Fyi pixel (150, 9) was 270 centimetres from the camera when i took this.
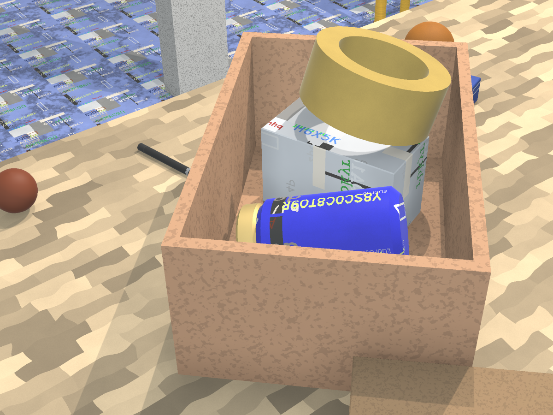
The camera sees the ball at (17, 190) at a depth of 69 centimetres.
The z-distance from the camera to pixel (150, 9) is 270 centimetres.
